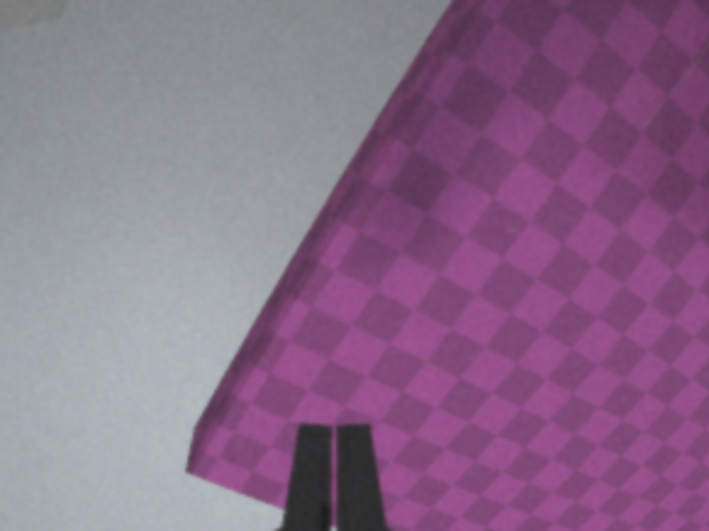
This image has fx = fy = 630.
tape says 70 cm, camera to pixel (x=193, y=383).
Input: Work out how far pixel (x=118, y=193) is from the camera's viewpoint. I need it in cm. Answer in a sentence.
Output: Pixel (x=118, y=193) sits 59.8 cm from the camera.
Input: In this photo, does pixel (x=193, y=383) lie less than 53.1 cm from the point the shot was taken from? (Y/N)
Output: N.
